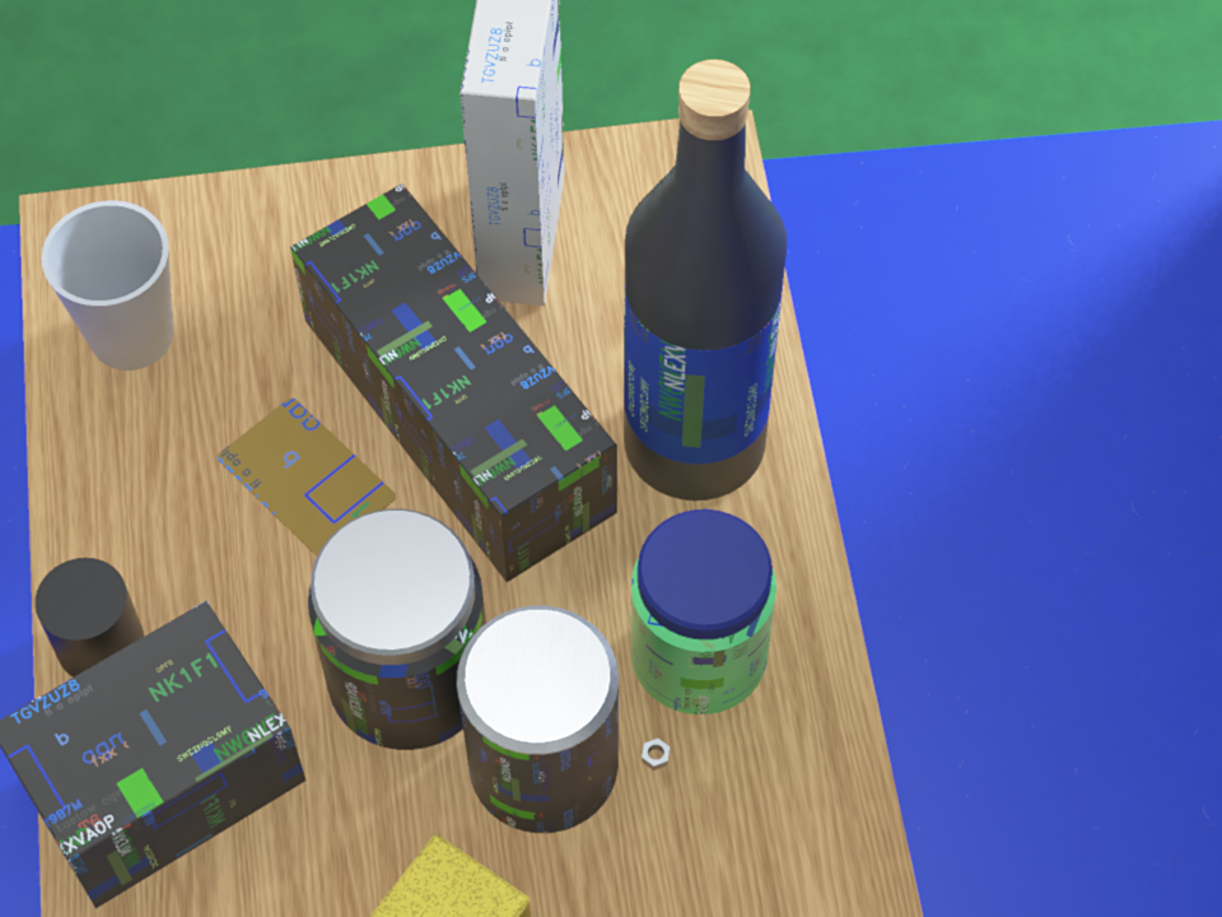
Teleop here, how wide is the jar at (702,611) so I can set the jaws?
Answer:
Probably around 6.7 centimeters.
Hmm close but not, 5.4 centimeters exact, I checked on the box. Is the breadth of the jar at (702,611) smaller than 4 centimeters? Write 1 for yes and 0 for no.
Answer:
0
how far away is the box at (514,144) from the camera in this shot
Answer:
That's 97.9 centimeters.
